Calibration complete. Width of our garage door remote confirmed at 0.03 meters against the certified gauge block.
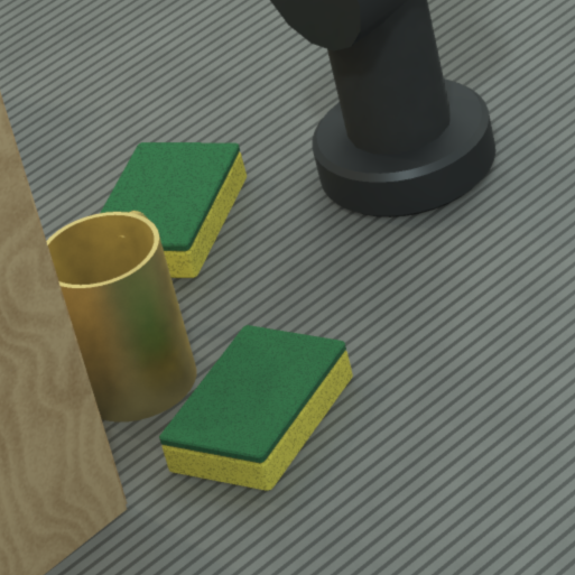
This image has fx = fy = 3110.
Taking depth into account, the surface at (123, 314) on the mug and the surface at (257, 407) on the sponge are 0.1 meters apart.
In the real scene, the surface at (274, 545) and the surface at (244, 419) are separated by 0.09 meters, point to point.
